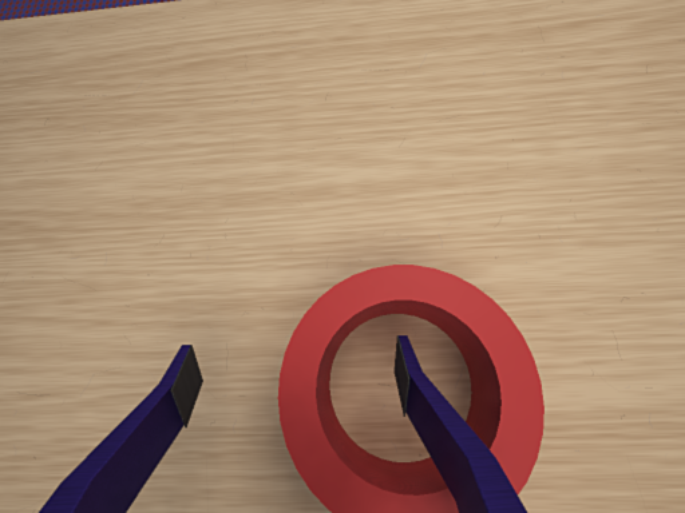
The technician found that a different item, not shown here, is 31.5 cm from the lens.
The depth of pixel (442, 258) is 21.2 cm.
